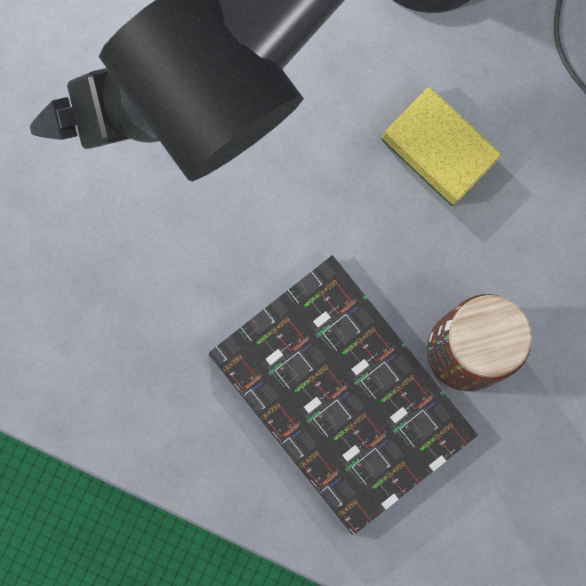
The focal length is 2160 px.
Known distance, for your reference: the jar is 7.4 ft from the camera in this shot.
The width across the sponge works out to 0.4 ft.
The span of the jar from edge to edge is 0.3 ft.
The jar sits 7.4 ft from the camera.
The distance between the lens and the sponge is 7.9 ft.
